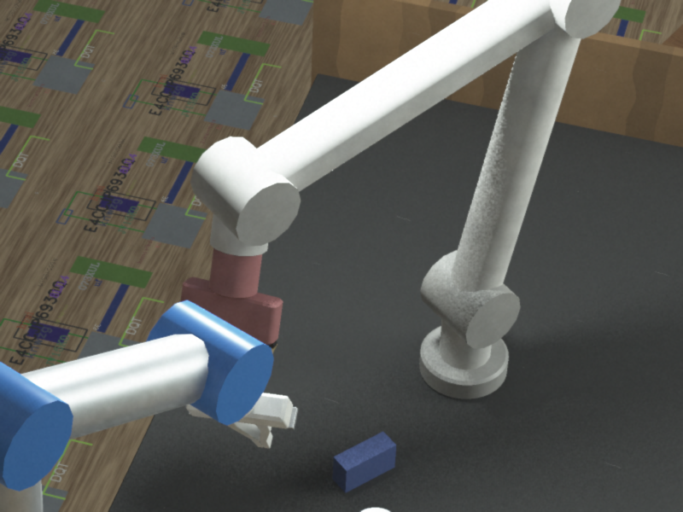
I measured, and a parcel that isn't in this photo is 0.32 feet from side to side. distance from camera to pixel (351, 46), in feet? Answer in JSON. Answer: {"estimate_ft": 11.2}
